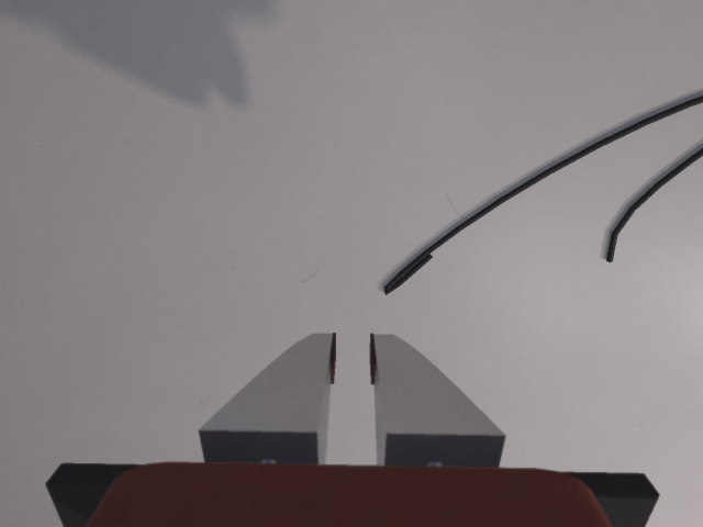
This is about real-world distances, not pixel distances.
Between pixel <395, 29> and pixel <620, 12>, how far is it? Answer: About 109mm
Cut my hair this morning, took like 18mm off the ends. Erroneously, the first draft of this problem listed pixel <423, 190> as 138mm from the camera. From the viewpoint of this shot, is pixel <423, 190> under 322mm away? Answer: Yes
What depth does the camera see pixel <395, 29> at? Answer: About 200mm
